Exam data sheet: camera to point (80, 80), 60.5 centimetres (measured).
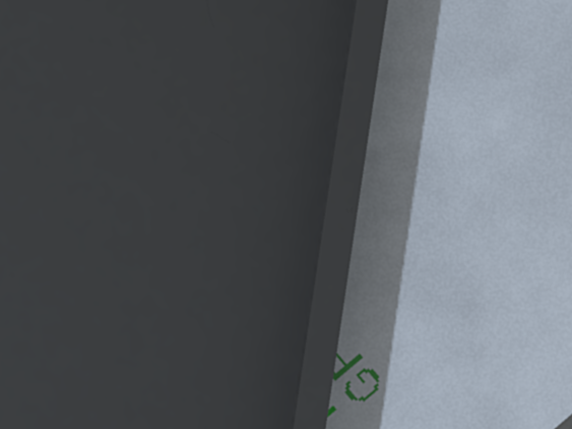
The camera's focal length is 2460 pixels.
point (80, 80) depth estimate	60.5 centimetres
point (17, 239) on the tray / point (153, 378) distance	4.8 centimetres
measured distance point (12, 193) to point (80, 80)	3.3 centimetres
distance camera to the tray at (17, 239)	59.9 centimetres
